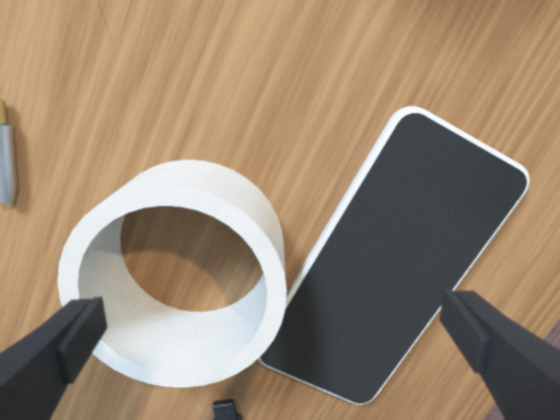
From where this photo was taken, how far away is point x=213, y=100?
19 centimeters
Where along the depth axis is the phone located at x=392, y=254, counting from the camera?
20.6 centimeters
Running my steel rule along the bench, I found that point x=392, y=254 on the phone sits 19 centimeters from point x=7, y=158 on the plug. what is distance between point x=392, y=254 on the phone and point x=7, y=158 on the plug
19 centimeters
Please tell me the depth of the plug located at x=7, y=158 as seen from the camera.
19.2 centimeters
